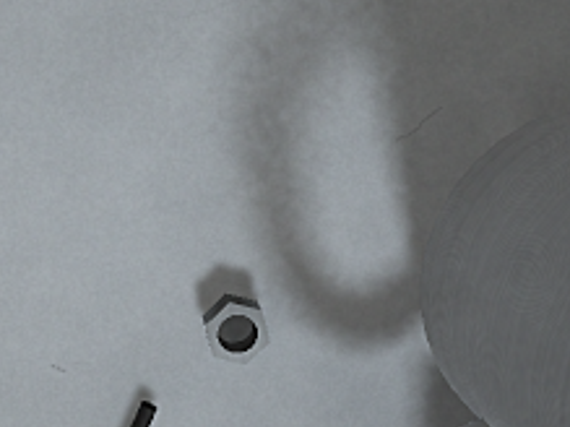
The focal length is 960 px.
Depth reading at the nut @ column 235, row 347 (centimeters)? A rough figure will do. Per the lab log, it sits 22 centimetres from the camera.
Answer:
22 centimetres
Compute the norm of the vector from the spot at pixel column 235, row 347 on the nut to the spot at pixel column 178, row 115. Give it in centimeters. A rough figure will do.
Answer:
5 centimetres
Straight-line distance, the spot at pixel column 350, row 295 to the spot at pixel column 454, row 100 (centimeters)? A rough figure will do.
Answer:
5 centimetres
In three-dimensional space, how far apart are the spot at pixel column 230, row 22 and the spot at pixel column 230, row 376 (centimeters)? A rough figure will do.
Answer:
8 centimetres
